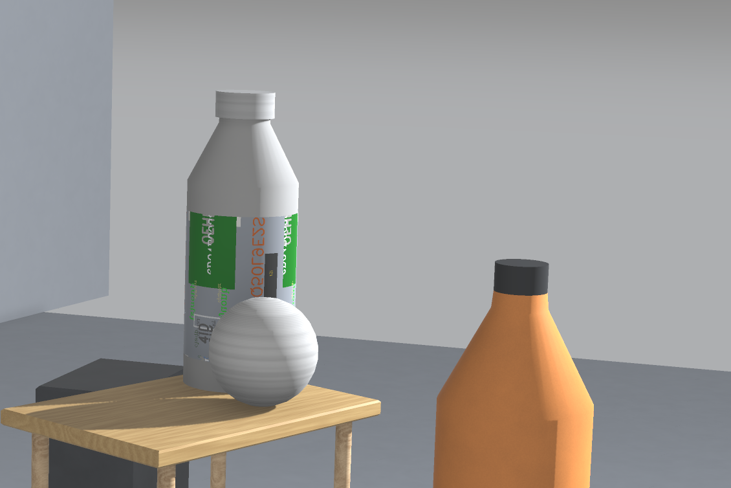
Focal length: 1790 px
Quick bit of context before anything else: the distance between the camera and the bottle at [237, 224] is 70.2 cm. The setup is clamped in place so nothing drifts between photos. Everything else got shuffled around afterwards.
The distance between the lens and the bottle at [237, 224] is 70.2 cm.
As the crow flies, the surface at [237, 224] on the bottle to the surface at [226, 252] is 1.2 cm.
